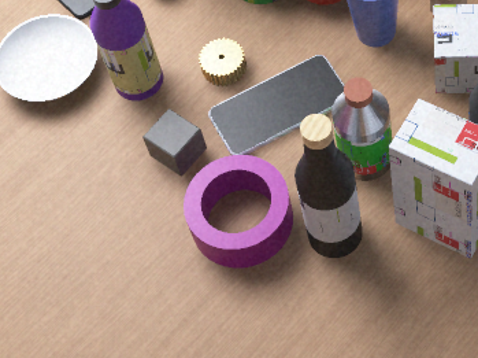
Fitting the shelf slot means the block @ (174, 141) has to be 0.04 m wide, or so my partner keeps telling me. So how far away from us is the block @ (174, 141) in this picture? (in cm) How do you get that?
Real span ~ 6.0 cm
Edge pixels: (155, 124), (195, 160)
Span in pixels = sqrt((195 - 155)**2 + (160 - 124)**2) = 54 px
Focal length ~ 1300 px
Distance from the camera = focal length * real span / span in pixels = 1300 * 6.0 / 54 = 144.4 cm
